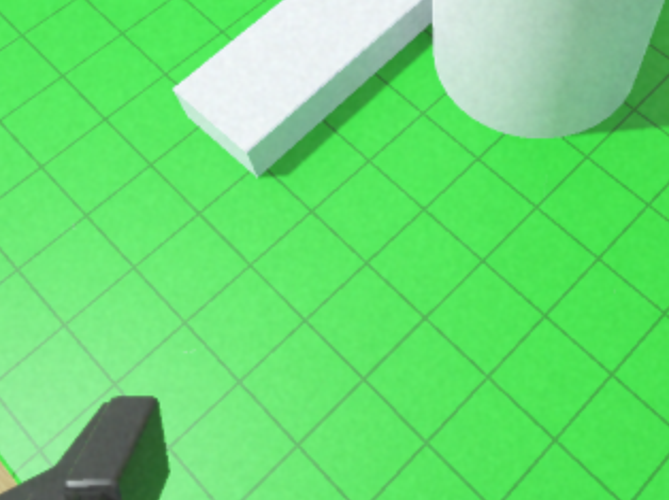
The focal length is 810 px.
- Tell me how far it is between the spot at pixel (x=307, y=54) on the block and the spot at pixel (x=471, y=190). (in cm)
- 8.7 cm.
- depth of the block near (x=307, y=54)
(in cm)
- 33.2 cm.
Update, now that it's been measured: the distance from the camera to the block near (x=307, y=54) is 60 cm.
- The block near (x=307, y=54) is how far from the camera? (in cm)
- 60 cm.
